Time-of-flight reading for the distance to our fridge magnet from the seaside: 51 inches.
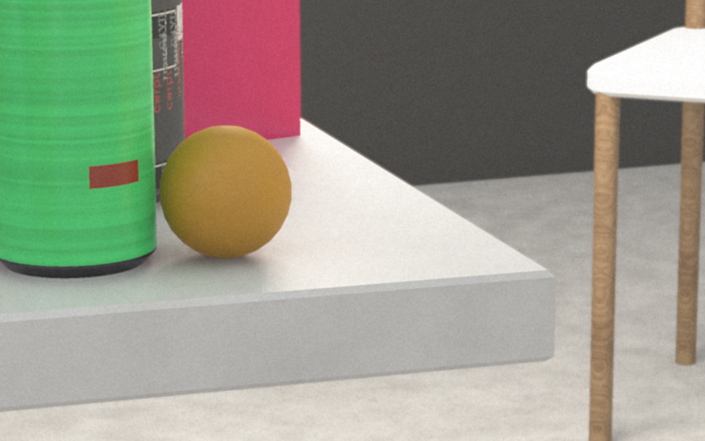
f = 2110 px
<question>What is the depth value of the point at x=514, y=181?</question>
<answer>160.8 inches.</answer>
